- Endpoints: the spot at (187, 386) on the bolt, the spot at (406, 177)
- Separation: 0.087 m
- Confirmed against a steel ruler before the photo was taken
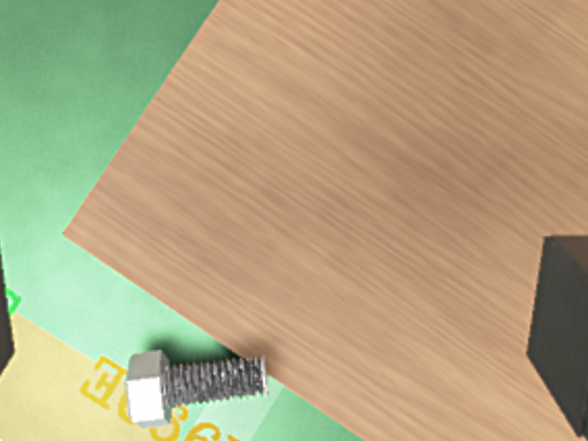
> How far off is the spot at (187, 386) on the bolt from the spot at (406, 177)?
0.087 m
